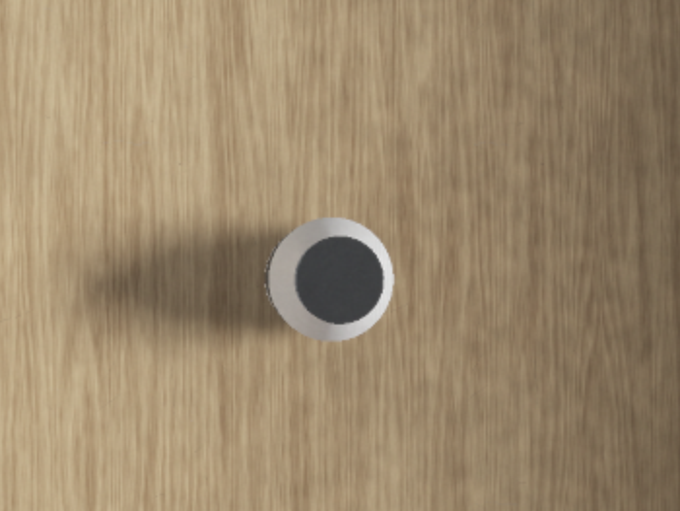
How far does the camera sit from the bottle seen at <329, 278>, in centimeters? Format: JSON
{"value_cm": 33.1}

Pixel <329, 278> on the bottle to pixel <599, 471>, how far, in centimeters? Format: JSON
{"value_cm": 19}

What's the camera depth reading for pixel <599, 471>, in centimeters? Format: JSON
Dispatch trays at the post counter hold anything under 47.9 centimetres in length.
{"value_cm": 44.5}

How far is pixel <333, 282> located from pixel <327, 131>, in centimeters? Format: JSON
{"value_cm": 12.2}

